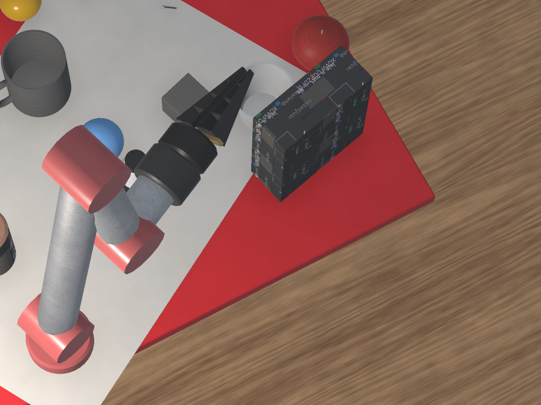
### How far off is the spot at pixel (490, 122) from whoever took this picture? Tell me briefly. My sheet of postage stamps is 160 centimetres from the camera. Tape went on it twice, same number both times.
The distance from the camera to the spot at pixel (490, 122) is 392 centimetres.

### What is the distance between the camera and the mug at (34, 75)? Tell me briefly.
The mug at (34, 75) has a depth from the camera of 307 centimetres.

